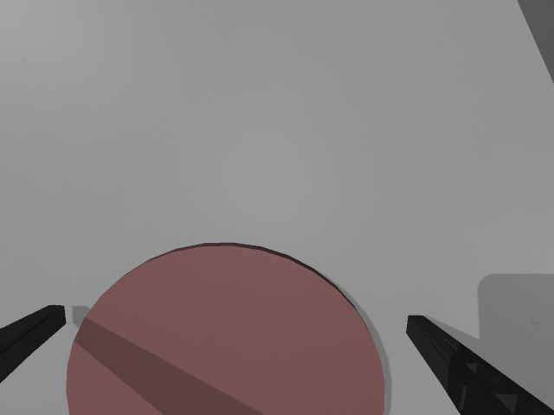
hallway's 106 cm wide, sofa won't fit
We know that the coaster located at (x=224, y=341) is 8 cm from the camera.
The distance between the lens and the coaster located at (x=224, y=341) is 8 cm.
